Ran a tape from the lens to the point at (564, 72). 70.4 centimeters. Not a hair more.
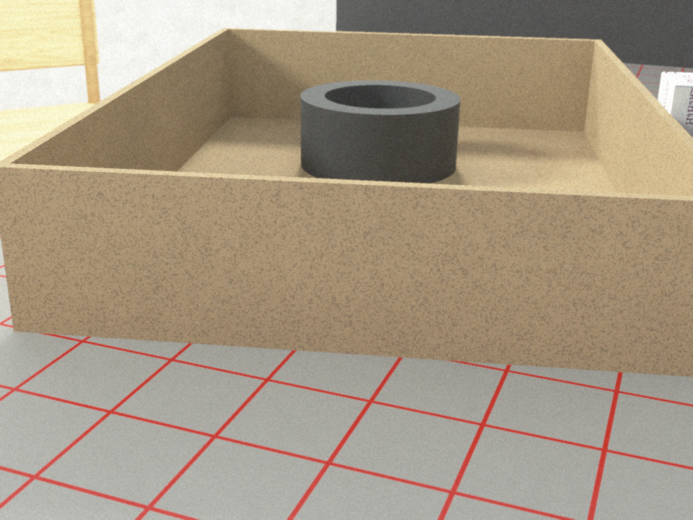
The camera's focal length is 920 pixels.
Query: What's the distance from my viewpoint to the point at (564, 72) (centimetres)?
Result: 70.4 centimeters.
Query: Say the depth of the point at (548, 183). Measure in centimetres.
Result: 59.3 centimeters.
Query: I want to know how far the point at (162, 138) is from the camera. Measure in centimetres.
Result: 56.8 centimeters.
